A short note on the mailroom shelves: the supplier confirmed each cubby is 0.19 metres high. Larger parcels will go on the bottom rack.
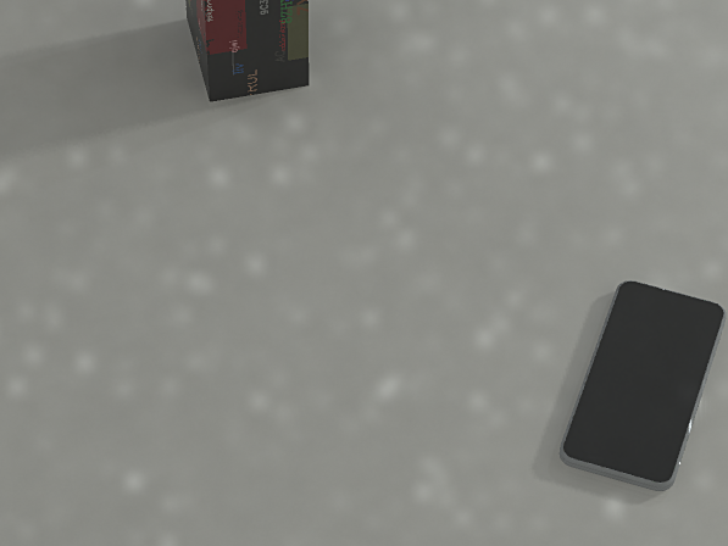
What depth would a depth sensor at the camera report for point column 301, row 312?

1.54 metres

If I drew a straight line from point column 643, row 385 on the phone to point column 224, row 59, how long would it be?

0.36 metres

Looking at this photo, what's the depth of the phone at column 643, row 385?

1.5 metres

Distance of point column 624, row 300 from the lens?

1.54 metres

